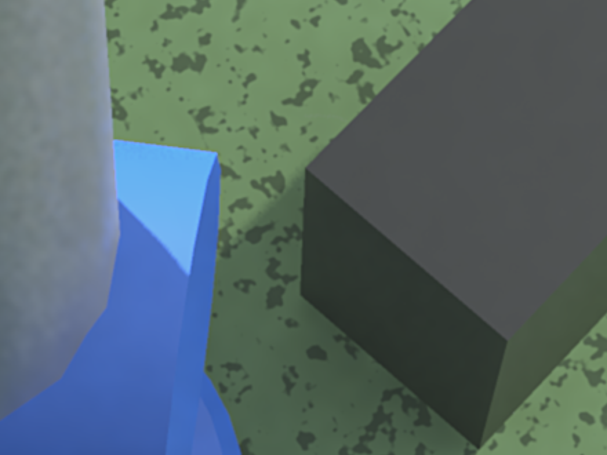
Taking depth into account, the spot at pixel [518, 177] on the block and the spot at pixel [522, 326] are 3.2 centimetres apart.
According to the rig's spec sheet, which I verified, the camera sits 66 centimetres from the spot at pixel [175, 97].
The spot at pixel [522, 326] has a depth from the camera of 56 centimetres.
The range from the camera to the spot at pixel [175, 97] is 66 centimetres.
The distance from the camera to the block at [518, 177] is 57.1 centimetres.
